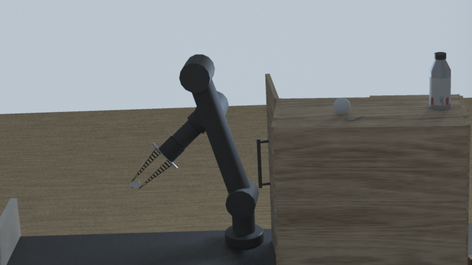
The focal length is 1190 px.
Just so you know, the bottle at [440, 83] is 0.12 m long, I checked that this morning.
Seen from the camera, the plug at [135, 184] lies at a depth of 2.83 m.
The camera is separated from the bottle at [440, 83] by 2.38 m.
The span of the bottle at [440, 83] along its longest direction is 0.12 m.
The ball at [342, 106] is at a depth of 2.39 m.
